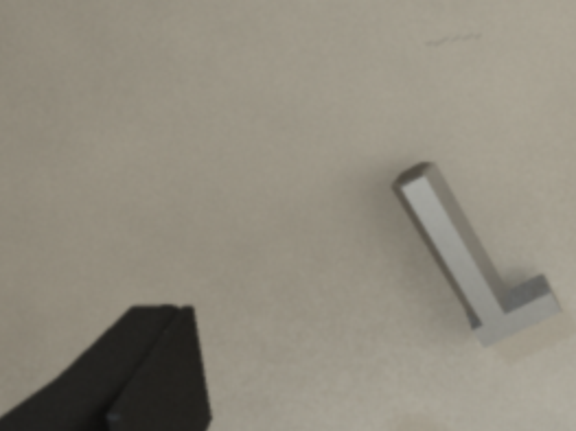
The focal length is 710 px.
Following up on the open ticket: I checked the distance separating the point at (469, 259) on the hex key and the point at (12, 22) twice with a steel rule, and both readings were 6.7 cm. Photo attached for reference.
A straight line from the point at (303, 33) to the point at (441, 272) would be 3.9 cm long.
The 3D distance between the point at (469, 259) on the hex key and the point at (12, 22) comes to 6.7 cm.
